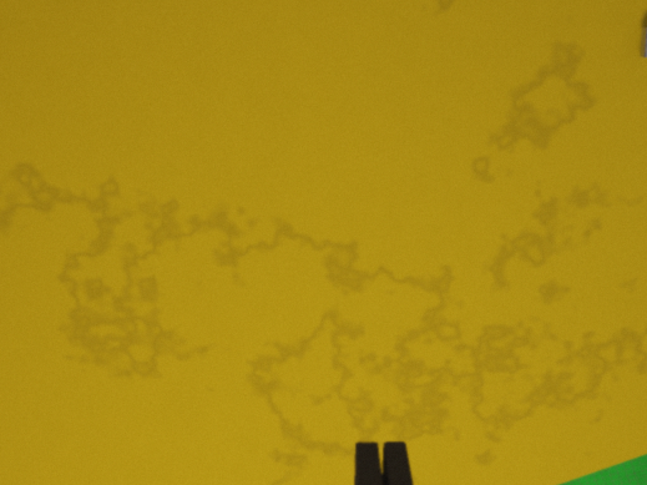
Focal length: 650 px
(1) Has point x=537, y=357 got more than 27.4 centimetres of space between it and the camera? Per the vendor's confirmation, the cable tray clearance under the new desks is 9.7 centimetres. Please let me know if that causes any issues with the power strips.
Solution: yes
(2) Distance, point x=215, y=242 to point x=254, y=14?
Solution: about 10.2 centimetres
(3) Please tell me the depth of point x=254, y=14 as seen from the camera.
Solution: about 26.4 centimetres
